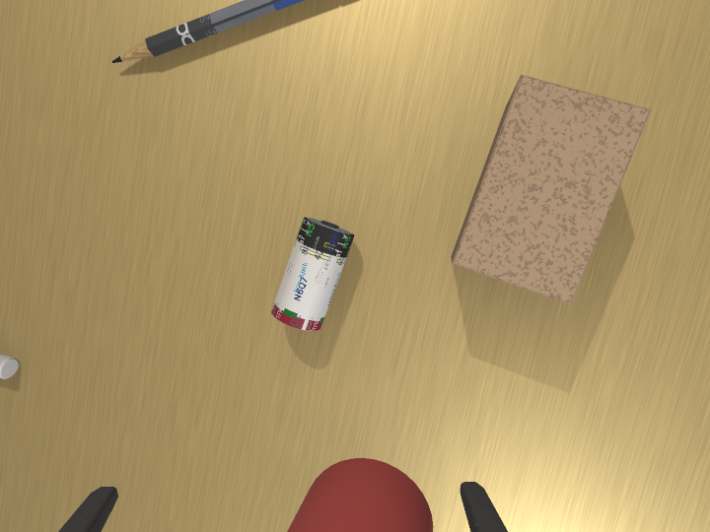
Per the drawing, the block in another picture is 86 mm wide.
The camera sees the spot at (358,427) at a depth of 239 mm.
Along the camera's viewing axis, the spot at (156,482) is 266 mm out.
